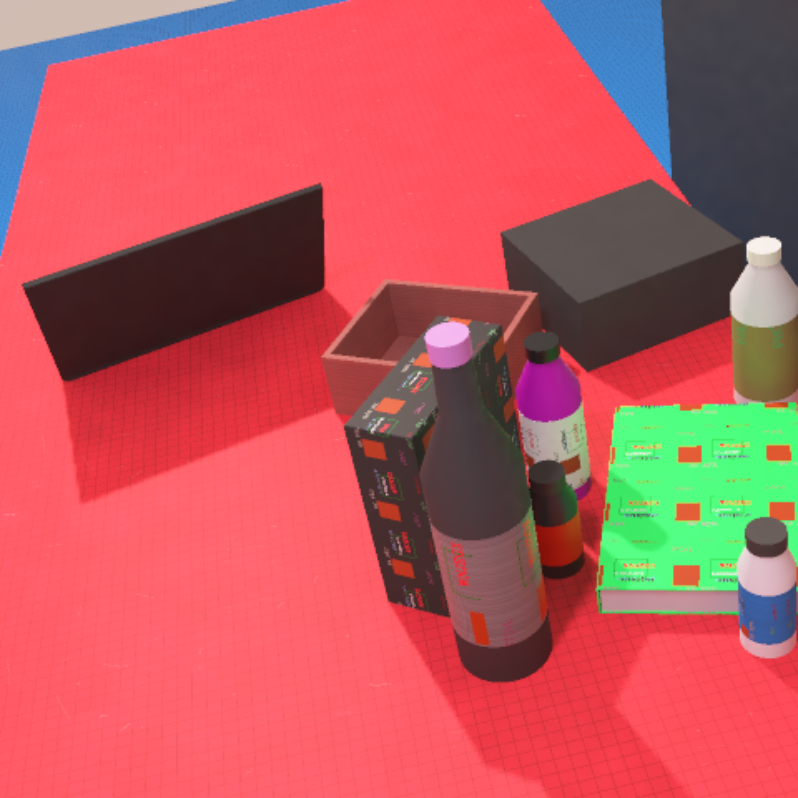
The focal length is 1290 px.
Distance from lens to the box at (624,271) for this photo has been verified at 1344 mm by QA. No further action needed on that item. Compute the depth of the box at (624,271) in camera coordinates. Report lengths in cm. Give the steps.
Distance = 134.4 cm (from the question)
So the depth is 134.4 cm.
